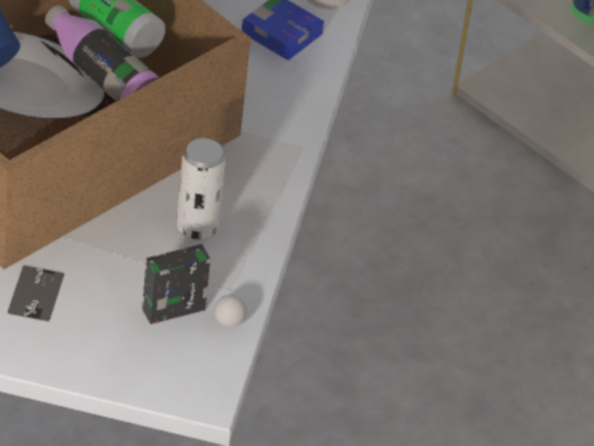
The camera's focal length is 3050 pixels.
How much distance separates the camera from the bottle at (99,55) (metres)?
3.87 m.
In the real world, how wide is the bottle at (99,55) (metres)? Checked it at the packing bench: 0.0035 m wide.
Roughly 0.06 m. The 0.0035 m figure must have the wrong number or unit.
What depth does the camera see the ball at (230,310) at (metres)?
3.72 m.
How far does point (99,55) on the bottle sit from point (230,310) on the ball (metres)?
0.38 m.
